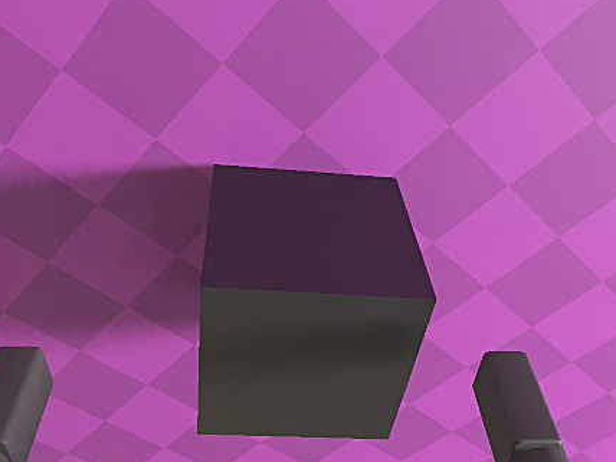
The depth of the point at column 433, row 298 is 138 millimetres.
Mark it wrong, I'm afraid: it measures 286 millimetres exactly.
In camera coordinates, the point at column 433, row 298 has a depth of 286 millimetres.
